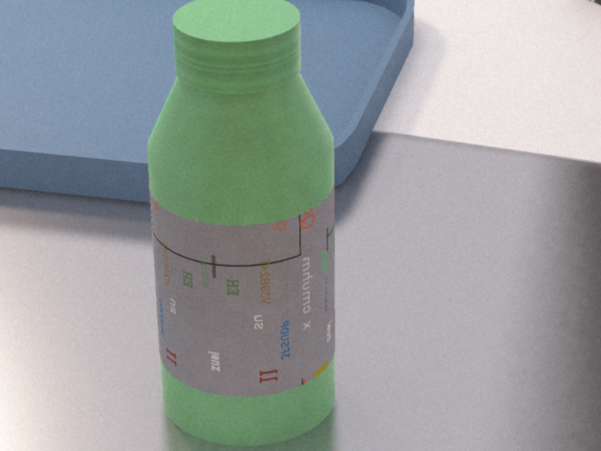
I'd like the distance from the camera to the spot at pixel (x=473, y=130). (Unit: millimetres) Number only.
600
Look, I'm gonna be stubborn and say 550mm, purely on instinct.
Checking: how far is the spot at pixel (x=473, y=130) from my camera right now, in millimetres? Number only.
600
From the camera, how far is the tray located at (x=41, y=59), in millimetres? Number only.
651
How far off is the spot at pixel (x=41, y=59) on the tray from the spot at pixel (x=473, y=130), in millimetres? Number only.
166
